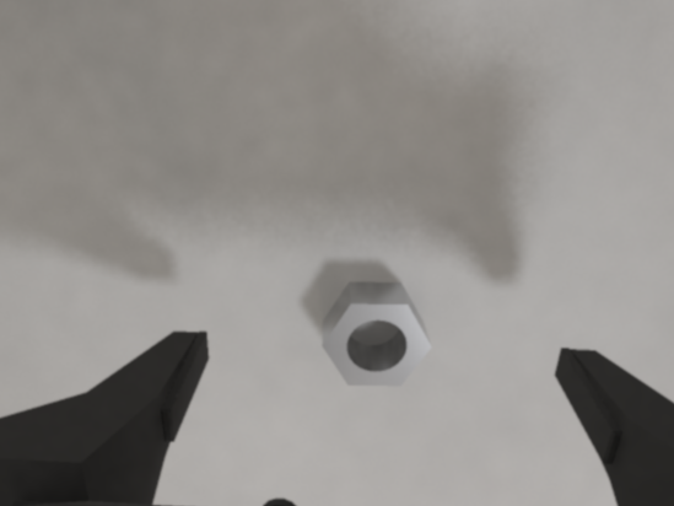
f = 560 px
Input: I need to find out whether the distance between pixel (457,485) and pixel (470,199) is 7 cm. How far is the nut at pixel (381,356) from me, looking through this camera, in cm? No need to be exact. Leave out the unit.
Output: 16
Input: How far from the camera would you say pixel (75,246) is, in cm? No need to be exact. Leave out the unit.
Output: 15
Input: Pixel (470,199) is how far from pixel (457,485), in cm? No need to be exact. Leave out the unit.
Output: 10
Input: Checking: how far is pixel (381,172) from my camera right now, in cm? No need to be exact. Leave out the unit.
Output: 15
